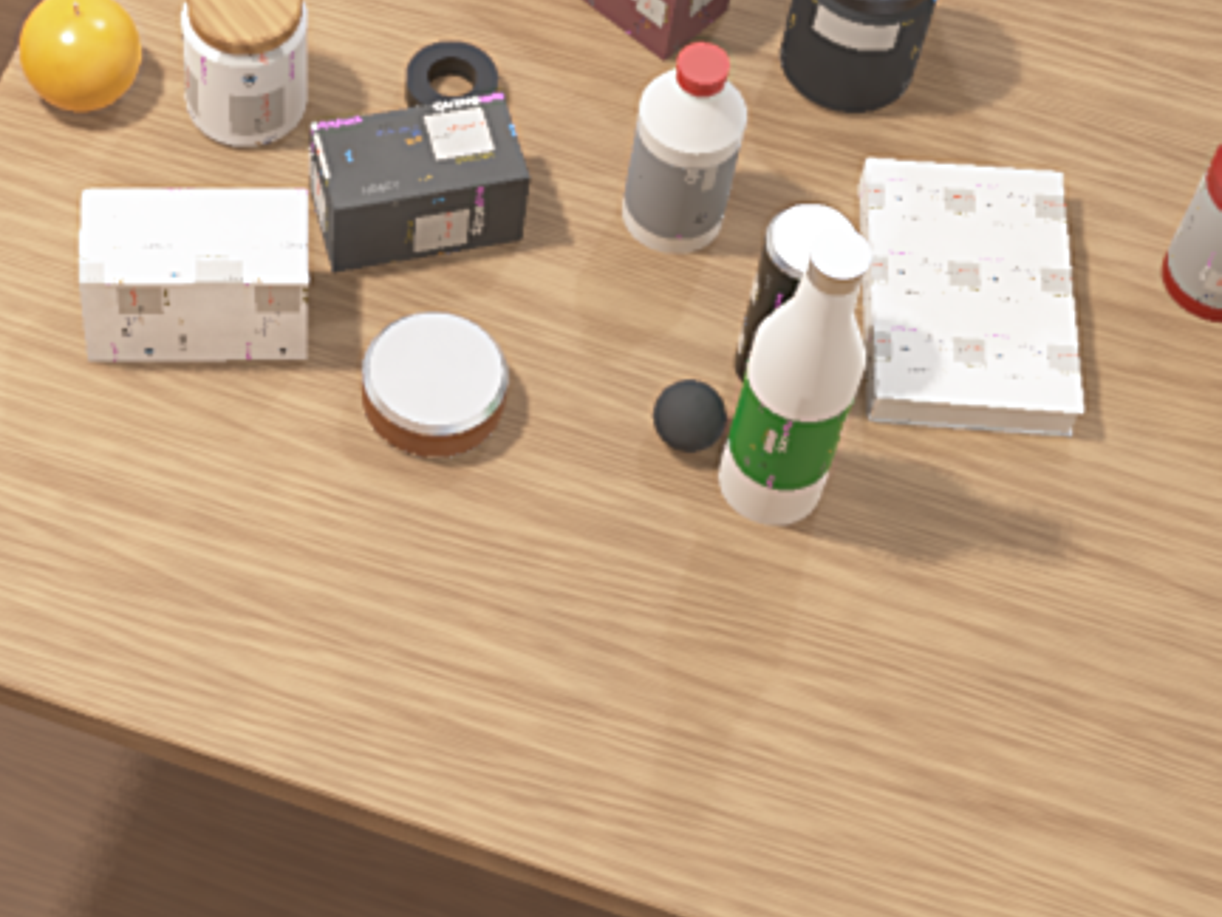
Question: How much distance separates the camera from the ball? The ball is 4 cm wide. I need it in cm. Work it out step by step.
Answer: Actual span = 4.0 cm (given)
Edge pixels: (654, 416), (725, 416)
Apparent span = 725 - 654 = 71 px
Focal length ~ 2640 px
Depth = focal length * actual span / apparent span = 2640 * 4.0 / 71 = 148.7 cm
